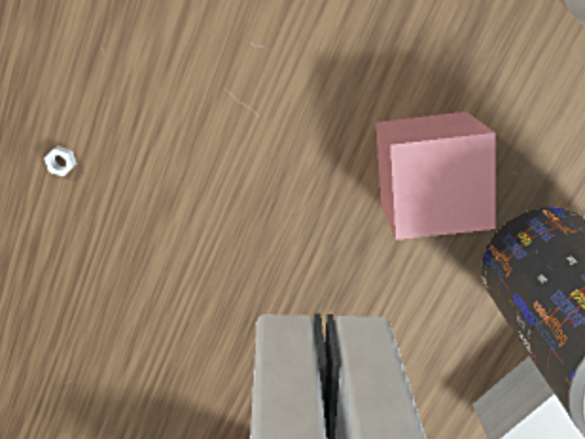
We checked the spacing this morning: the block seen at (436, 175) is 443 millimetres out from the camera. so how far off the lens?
443 millimetres
